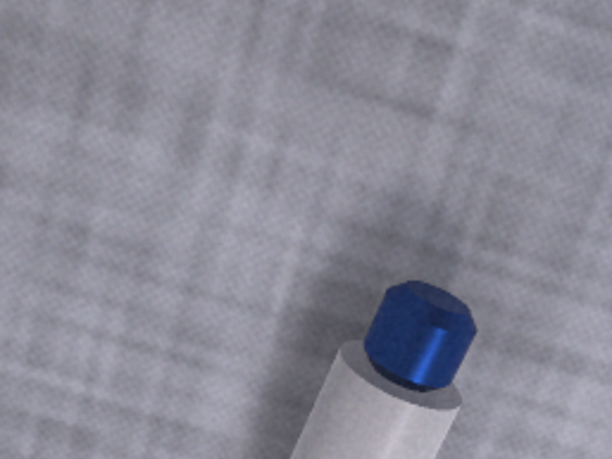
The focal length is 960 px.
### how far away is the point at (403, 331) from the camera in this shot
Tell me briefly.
It's roughly 14.1 cm from the lens.

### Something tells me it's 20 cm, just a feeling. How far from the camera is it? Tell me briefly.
Roughly 14.1 cm from the viewpoint.

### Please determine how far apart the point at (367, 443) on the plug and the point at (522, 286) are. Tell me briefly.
It's about 3.7 cm.

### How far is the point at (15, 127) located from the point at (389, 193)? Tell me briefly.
Somewhere around 5.9 cm.

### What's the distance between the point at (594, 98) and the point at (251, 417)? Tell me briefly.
Looks like 7.8 cm.

